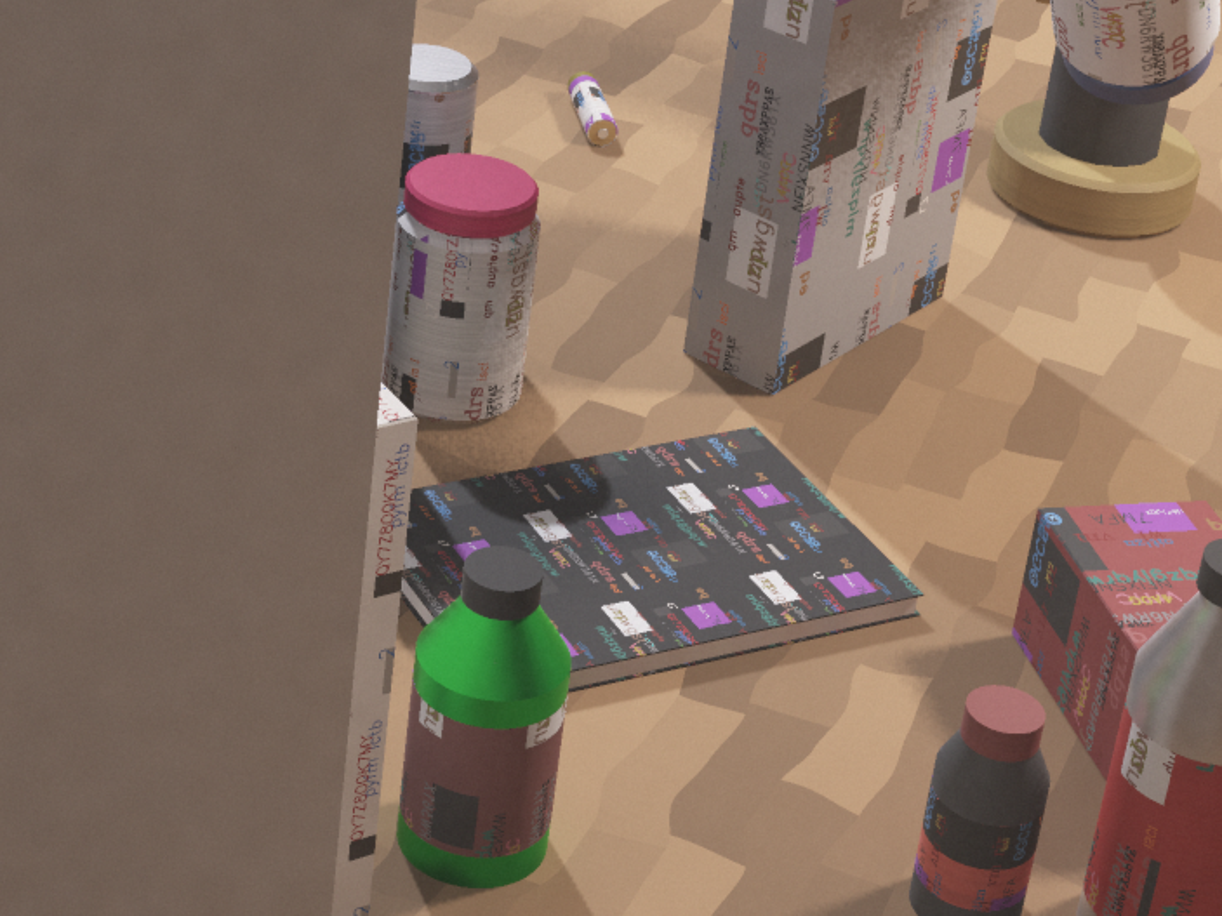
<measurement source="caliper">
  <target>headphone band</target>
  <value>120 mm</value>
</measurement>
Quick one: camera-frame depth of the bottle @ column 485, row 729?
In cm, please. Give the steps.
Physical size ≈ 13.6 cm
Edge pixels: (467, 887), (505, 547)
Apparent size = √((505 − 467)² + (887 − 547)²) = 342 px
Focal length ≈ 3010 px
Distance = focal length × physical size / apparent size = 3010 × 13.6 / 342 = 119.7 cm
